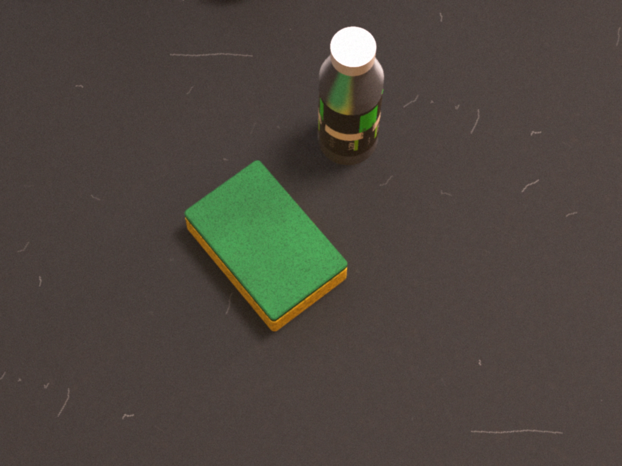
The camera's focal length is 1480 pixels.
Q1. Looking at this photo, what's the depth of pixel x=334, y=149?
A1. 108.1 centimetres

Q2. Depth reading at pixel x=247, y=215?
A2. 105.4 centimetres

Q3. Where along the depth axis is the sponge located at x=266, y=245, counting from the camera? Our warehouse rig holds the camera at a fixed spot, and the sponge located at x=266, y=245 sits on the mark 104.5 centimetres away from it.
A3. 104.5 centimetres

